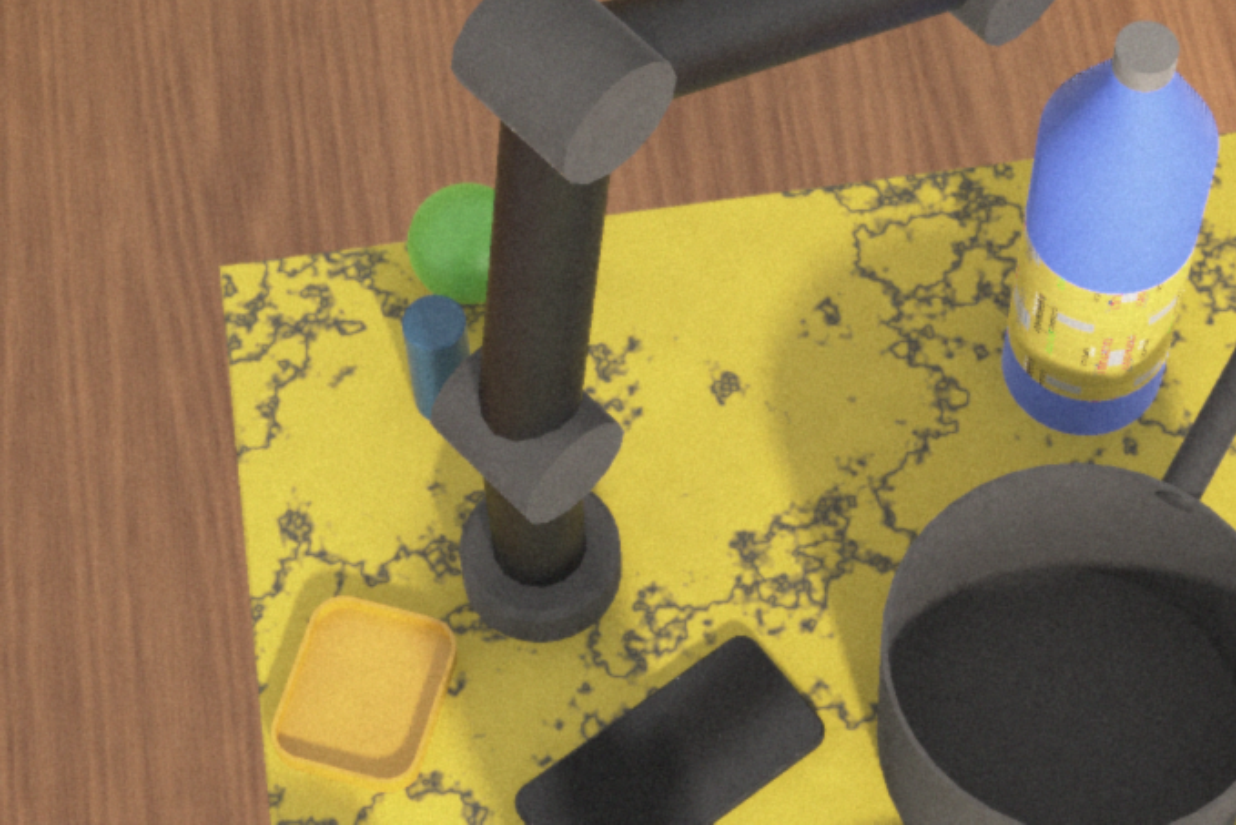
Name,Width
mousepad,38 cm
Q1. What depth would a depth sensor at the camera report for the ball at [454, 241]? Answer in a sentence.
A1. The camera is separated from the ball at [454, 241] by 176 cm.

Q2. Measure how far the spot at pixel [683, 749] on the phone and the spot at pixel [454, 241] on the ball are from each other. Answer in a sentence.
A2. A string stretched from the spot at pixel [683, 749] on the phone to the spot at pixel [454, 241] on the ball would measure 30 cm.

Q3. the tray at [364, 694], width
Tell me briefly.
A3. The width of the tray at [364, 694] is 8 cm.

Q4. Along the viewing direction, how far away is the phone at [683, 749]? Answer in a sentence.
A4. The z-distance from the camera to the phone at [683, 749] is 167 cm.

